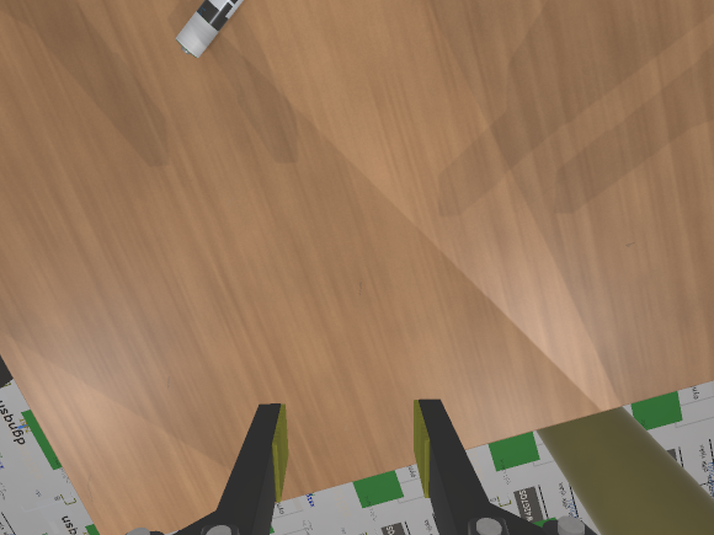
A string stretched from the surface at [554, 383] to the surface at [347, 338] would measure 10 centimeters.
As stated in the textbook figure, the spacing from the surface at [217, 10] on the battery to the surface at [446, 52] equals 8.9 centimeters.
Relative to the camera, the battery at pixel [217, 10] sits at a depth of 18.9 centimeters.
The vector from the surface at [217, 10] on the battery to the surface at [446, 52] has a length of 8.9 centimeters.
